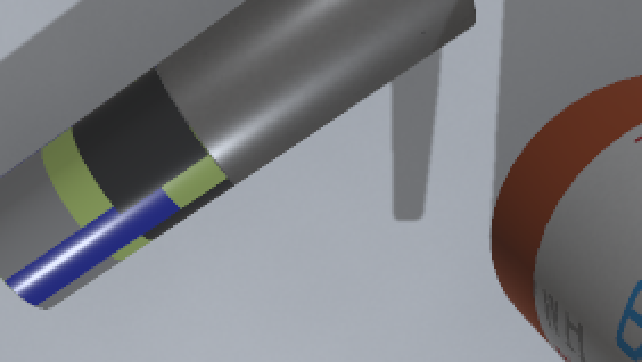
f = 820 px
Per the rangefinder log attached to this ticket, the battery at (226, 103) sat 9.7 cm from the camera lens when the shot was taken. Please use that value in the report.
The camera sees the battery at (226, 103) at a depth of 9.7 cm.
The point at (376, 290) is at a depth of 13 cm.
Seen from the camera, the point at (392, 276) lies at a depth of 12.9 cm.
